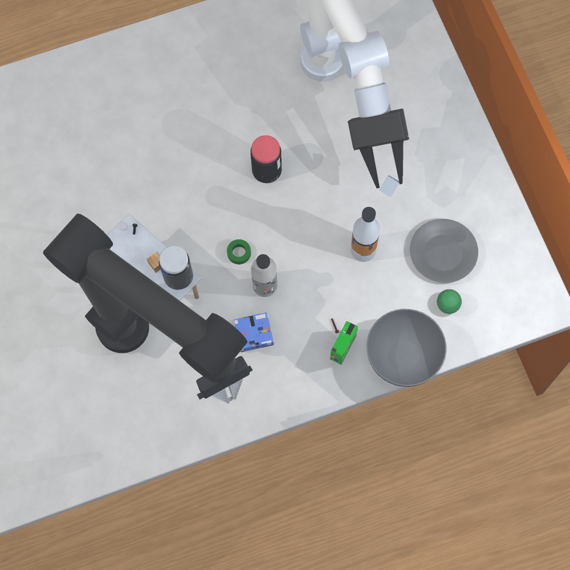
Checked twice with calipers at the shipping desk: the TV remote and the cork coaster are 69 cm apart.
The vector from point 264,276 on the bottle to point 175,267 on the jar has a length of 24 cm.
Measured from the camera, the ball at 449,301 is 273 cm away.
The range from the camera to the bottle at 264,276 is 267 cm.
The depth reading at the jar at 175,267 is 252 cm.
